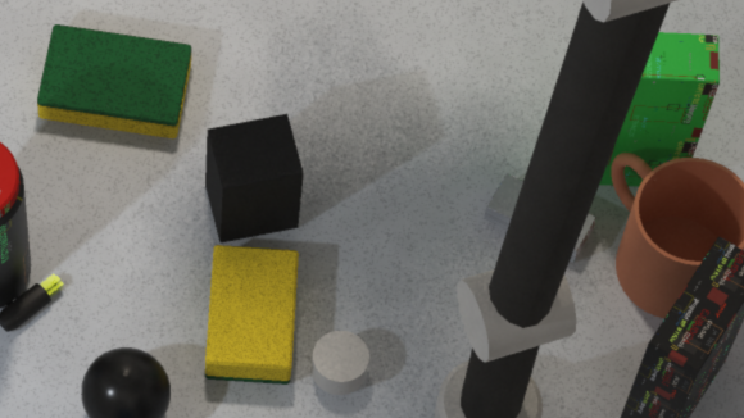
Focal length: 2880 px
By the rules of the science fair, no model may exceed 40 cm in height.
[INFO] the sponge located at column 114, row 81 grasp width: 8 cm
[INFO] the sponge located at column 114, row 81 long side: 11 cm
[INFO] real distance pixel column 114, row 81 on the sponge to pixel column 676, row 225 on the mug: 45 cm
